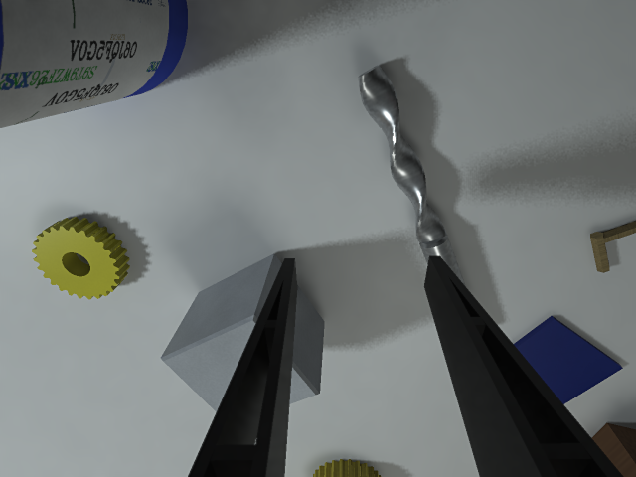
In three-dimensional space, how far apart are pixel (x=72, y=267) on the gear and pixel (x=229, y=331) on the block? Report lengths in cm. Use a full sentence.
The straight-line distance between pixel (x=72, y=267) on the gear and pixel (x=229, y=331) on the block is 8.9 centimetres.
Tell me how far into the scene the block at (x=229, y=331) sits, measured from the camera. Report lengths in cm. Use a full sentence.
In camera coordinates, the block at (x=229, y=331) has a depth of 12.5 centimetres.
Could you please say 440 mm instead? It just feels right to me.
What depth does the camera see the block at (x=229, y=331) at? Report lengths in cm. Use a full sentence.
The block at (x=229, y=331) sits 12.5 centimetres from the camera.
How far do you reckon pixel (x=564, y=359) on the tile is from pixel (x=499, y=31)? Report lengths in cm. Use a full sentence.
Between pixel (x=564, y=359) on the tile and pixel (x=499, y=31), the distance is 14.9 centimetres.
